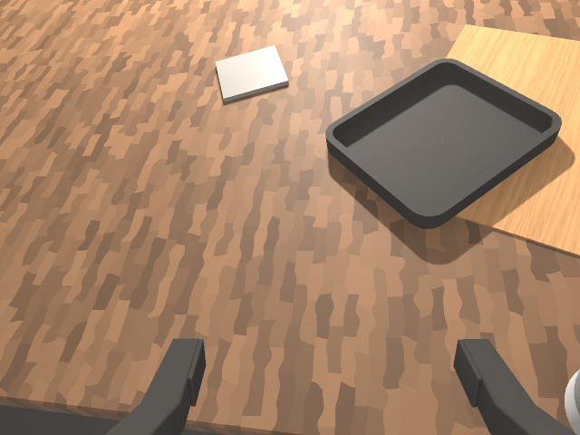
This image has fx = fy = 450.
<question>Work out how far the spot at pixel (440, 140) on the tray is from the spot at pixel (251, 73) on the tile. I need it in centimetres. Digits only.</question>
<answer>24</answer>
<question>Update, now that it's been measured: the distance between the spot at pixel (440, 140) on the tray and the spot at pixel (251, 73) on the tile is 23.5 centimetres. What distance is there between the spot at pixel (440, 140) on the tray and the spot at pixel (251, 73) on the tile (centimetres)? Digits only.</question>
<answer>23.5</answer>
